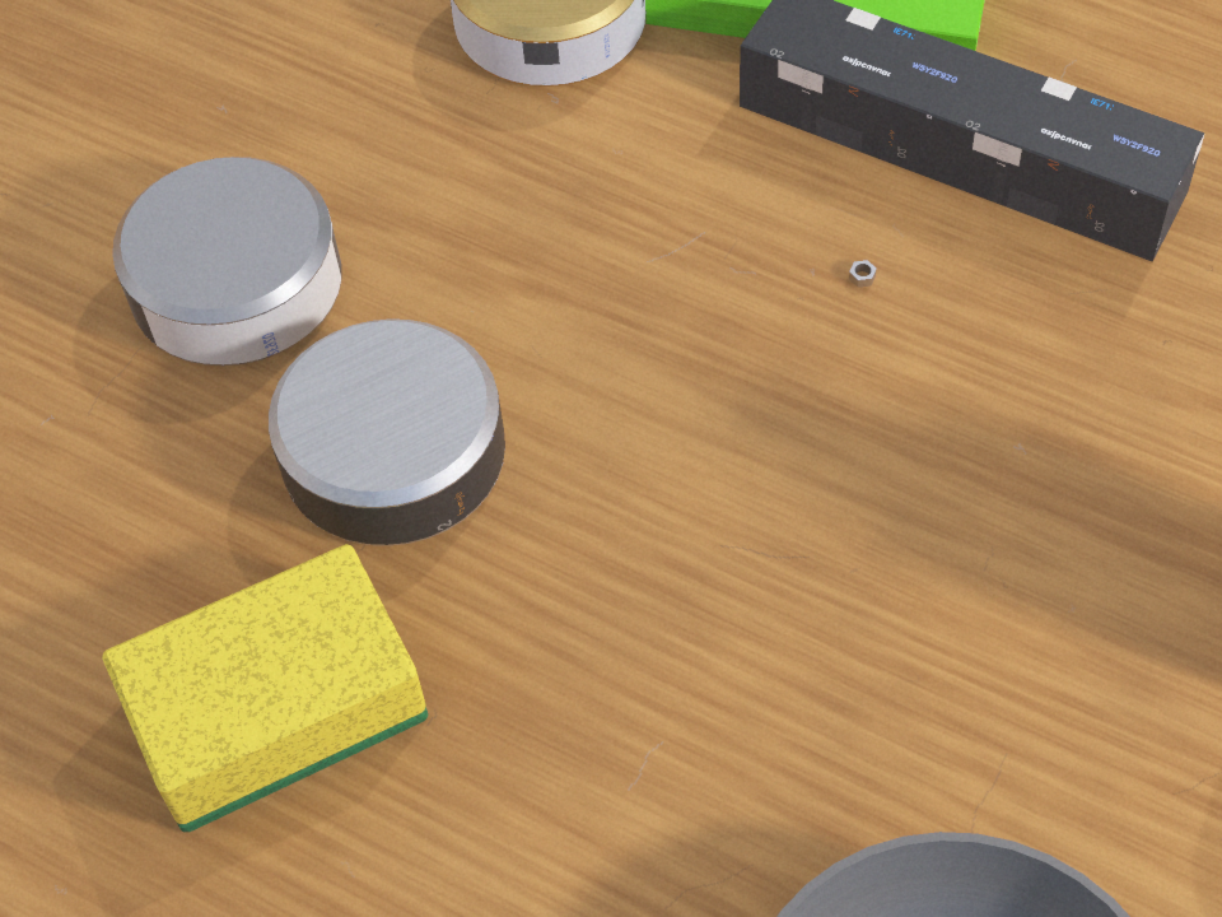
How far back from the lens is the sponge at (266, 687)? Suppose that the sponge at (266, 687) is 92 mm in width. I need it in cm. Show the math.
Actual size ~ 9.2 cm (as stated)
Edge pixels: (139, 744), (396, 630)
Apparent size = sqrt((396 - 139)**2 + (744 - 630)**2) = 281 px
Focal length ~ 2030 px
Depth = focal length * actual size / apparent size = 2030 * 9.2 / 281 = 66.5 cm
